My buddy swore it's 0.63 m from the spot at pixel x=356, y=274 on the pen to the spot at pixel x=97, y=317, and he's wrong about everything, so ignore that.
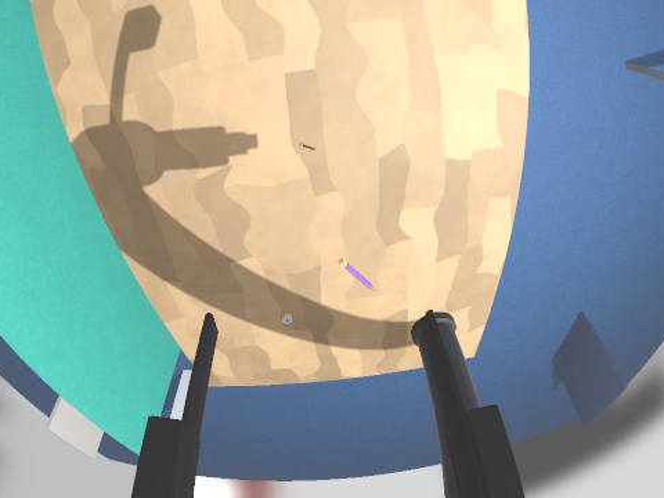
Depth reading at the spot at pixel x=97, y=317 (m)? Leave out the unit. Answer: 0.5
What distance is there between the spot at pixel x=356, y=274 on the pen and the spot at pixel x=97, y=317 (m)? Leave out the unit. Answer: 0.51
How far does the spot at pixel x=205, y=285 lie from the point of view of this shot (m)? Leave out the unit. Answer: 0.5
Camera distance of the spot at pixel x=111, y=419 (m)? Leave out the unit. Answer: 0.46
